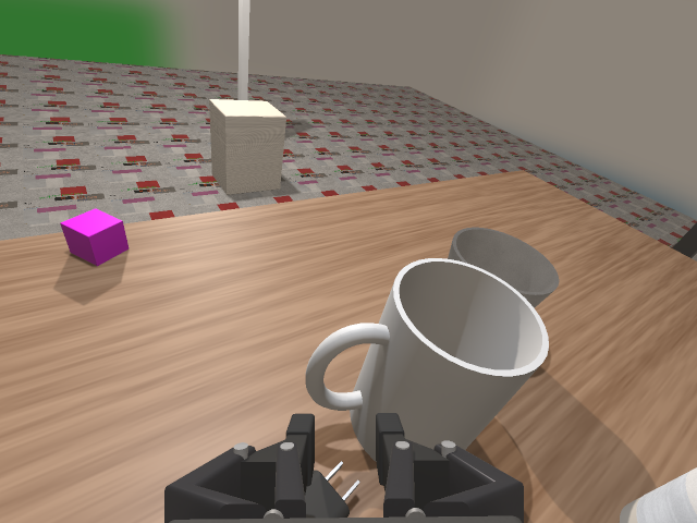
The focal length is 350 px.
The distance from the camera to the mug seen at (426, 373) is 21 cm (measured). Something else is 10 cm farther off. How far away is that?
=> 31 cm
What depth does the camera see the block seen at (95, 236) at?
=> 37.1 cm
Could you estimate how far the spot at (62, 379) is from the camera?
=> 28.6 cm
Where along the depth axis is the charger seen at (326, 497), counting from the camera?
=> 23.1 cm
